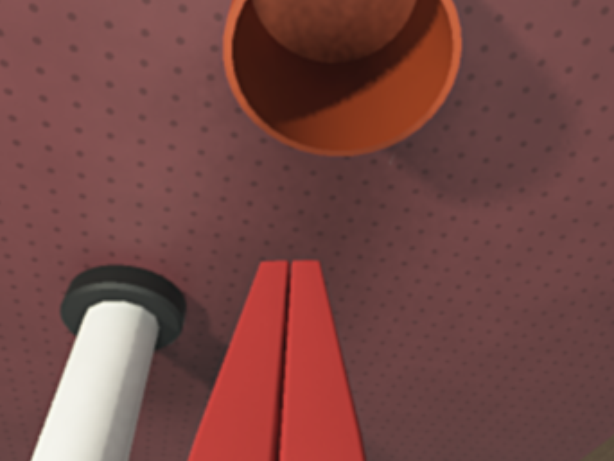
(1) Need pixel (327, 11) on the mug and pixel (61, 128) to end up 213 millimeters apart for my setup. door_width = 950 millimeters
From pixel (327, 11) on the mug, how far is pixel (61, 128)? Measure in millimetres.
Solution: 170 millimeters
